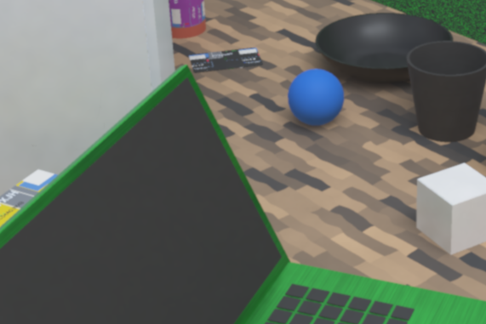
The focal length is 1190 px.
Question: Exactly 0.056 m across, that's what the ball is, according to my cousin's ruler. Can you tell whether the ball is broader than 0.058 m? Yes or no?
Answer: No

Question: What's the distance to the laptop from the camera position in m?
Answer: 0.891 m

